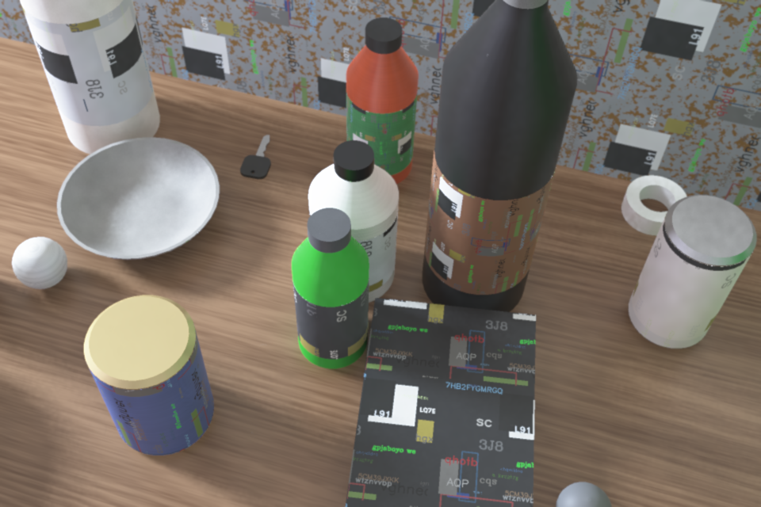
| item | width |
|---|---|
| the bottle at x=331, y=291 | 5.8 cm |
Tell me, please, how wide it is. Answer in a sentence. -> The answer is 5.8 cm.
